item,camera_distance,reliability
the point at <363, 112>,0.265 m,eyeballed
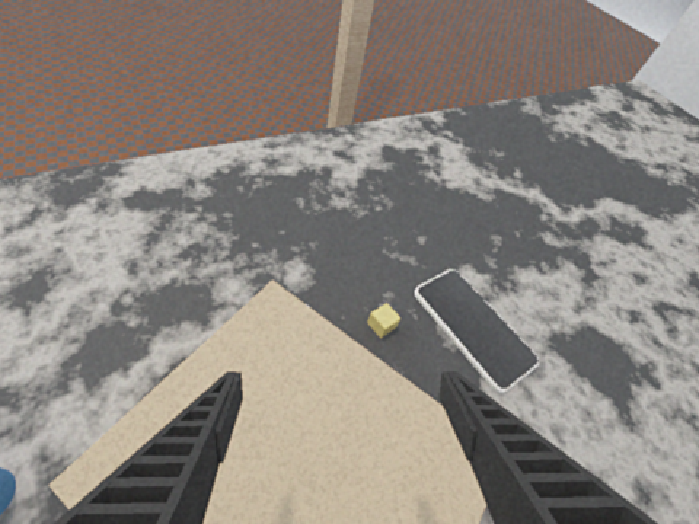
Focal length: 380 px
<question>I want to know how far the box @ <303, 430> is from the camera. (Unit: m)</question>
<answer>0.278 m</answer>
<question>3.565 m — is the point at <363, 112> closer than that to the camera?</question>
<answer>Yes</answer>
